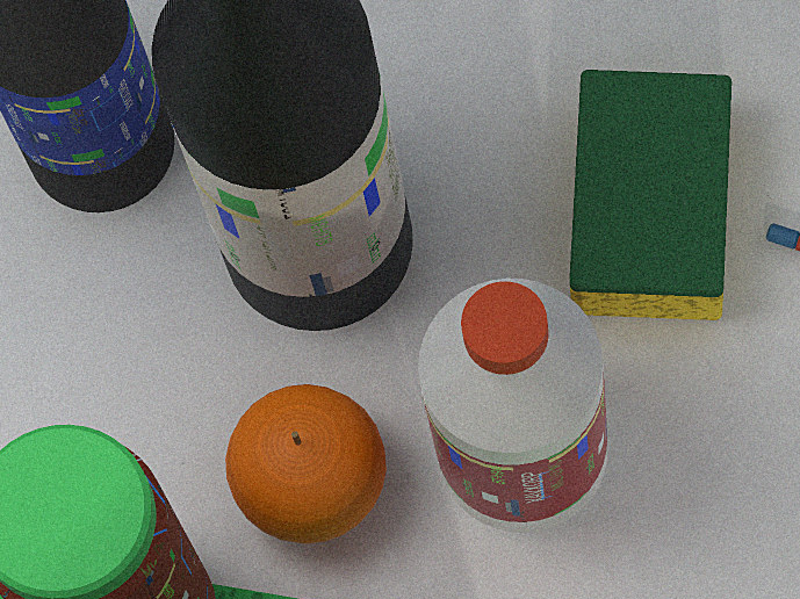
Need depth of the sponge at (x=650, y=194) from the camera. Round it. about 123 centimetres
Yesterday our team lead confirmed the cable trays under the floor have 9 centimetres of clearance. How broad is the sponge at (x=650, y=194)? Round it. about 6 centimetres
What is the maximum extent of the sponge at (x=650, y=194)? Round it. about 10 centimetres
